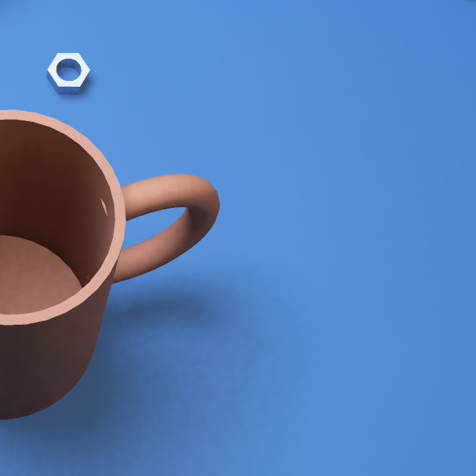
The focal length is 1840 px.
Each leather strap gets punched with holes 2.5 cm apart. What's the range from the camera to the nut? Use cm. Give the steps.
Physical size ≈ 1.5 cm
Endpoints: (47, 73), (89, 73)
Size in pixels = 89 - 47 = 42 px
Depth = focal length × physical size / size in pixels = 1840 × 1.5 / 42 = 65.7 cm
